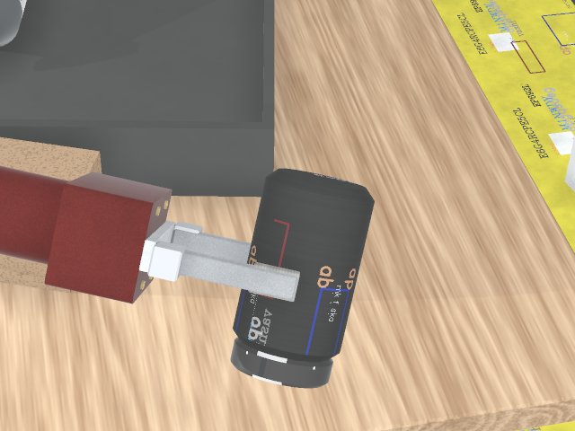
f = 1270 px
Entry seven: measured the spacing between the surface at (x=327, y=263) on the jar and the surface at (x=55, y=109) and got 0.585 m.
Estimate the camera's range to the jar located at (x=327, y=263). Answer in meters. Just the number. 0.682
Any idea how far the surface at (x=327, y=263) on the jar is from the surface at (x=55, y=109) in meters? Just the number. 0.585
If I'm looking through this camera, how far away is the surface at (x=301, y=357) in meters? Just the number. 0.69
